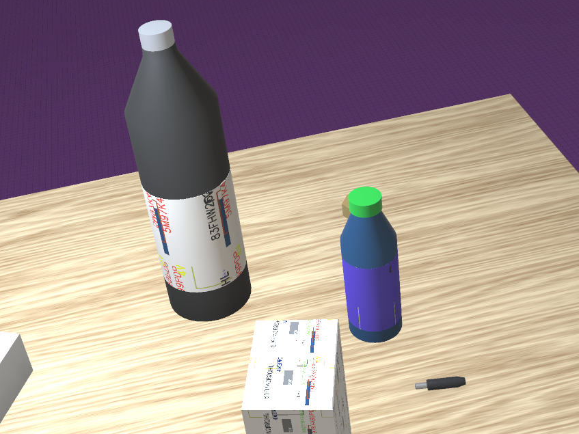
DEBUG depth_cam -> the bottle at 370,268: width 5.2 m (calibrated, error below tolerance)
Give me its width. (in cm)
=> It looks closer to 5.2 centimeters, so I'd double-check that 5.2 m.
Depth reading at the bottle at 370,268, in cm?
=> about 87.3 centimeters
